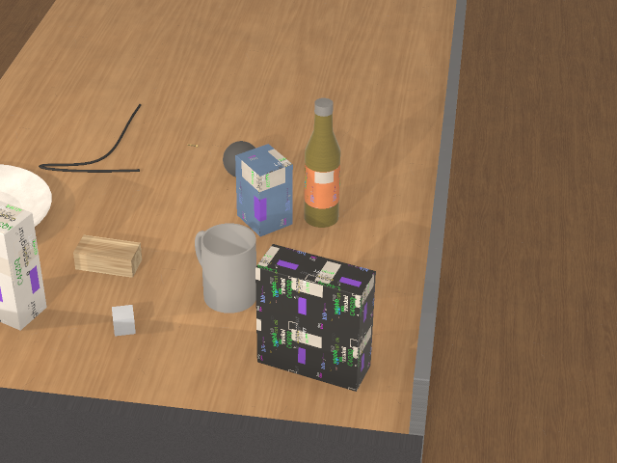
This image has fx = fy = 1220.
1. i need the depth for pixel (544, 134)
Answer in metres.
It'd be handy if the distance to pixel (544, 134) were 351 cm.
4 meters
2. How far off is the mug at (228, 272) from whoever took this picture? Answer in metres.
1.87 meters
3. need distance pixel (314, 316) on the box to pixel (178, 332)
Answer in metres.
0.26 meters
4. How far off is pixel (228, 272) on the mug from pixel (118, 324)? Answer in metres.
0.18 meters
